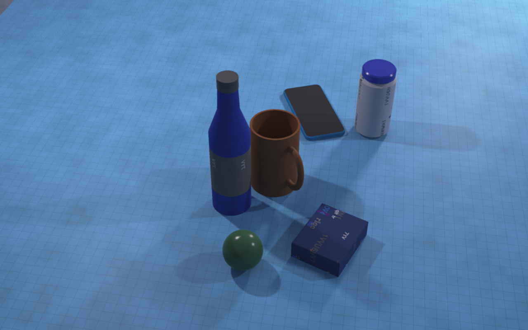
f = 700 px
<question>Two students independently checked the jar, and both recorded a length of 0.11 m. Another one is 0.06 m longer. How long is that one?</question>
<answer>It works out to 0.17 m.</answer>
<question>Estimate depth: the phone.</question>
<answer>That's 1.028 m.</answer>
